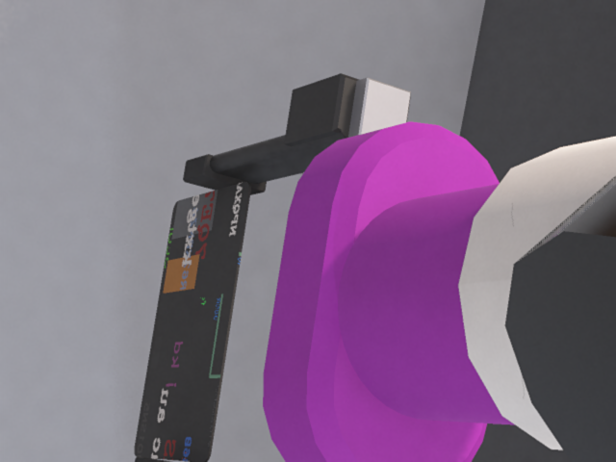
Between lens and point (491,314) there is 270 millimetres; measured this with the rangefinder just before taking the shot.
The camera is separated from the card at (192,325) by 453 millimetres.
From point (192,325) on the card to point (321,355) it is 129 millimetres.
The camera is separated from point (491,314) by 270 millimetres.
